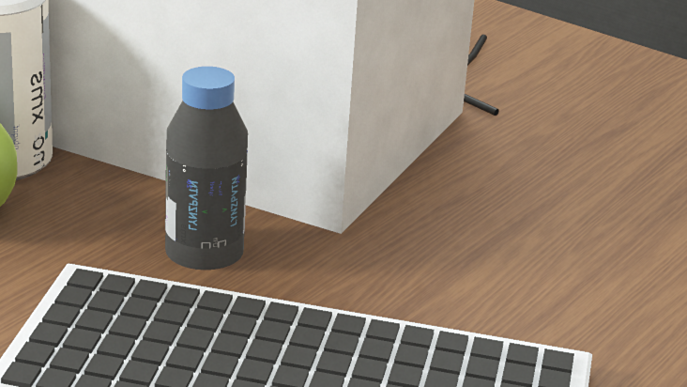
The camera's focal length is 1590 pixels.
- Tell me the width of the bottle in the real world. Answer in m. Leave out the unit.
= 0.05
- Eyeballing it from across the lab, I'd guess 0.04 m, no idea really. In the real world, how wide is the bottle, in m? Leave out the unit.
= 0.05
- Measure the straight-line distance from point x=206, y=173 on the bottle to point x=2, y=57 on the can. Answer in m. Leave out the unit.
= 0.16
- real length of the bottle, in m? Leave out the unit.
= 0.12
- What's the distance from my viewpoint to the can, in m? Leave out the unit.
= 0.98
